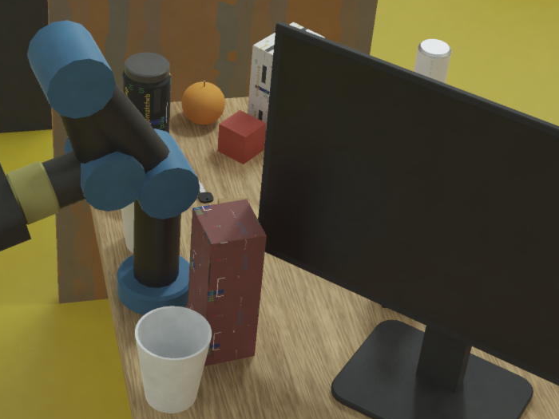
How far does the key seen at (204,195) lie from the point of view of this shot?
1.87 meters
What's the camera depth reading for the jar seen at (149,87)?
1.87 meters
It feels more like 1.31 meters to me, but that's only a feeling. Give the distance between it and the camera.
1.87 meters
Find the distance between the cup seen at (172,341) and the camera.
1.56 meters
